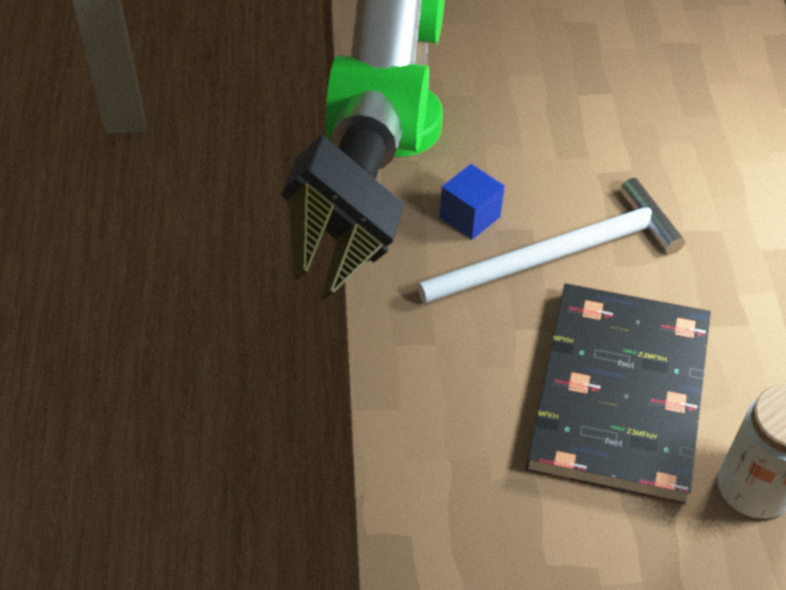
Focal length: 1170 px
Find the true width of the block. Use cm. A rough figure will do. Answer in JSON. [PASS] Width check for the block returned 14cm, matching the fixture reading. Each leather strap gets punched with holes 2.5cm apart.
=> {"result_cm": 14}
